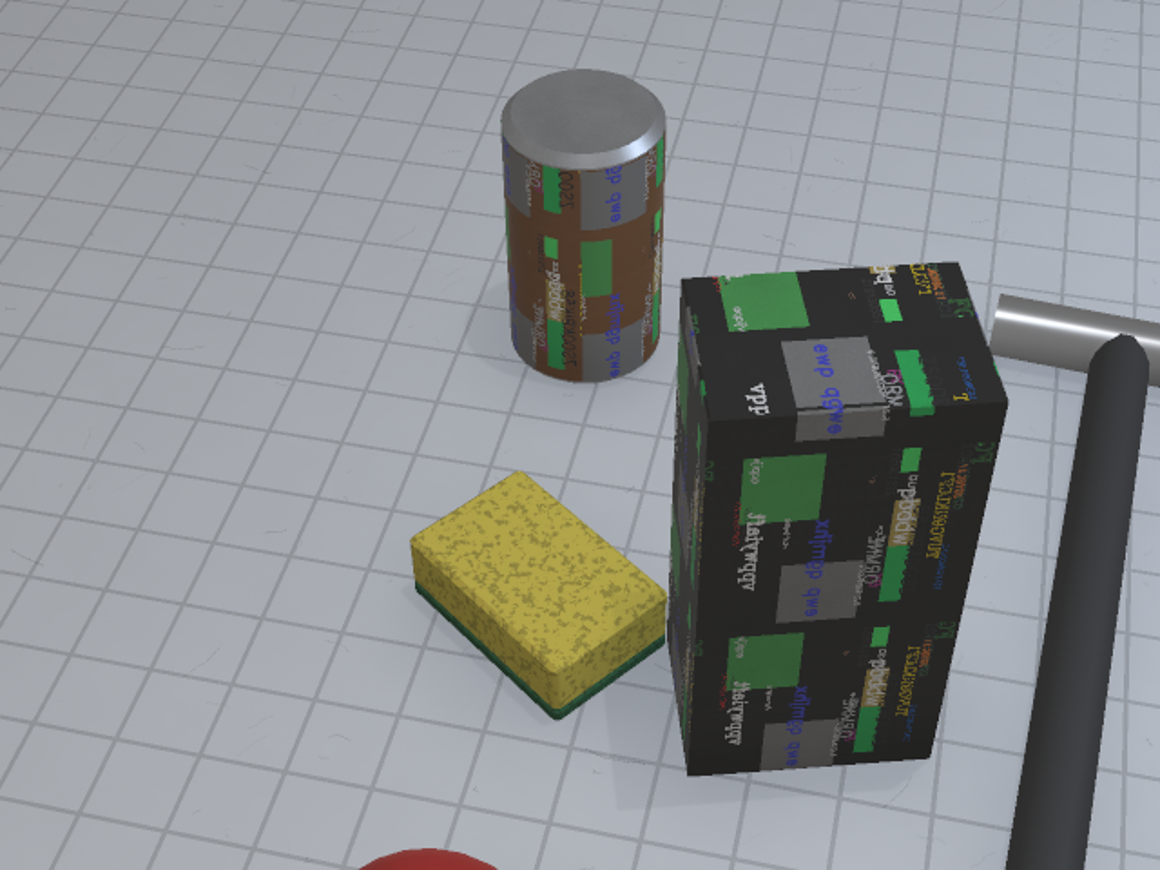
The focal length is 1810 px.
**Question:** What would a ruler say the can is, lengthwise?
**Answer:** about 5.2 in

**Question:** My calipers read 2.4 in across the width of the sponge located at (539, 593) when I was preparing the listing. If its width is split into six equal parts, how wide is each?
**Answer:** 0.4 in

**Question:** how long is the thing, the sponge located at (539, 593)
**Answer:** about 3.5 in

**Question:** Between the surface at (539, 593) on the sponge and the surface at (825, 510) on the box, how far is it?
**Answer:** about 5.8 in

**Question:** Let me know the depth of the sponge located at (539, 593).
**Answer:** about 25.8 in

